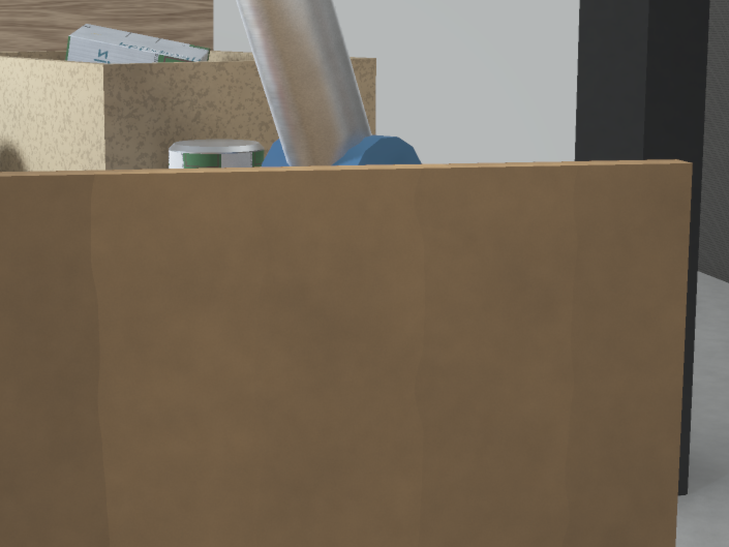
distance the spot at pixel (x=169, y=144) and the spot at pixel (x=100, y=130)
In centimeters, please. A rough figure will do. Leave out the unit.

6

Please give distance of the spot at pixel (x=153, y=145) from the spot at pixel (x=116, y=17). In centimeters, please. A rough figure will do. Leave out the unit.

164

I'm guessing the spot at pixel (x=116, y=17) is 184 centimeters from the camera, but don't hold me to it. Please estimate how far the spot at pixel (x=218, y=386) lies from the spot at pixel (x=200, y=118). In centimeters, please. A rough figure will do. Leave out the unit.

47

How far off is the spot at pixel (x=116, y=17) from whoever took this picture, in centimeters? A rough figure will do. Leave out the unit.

273

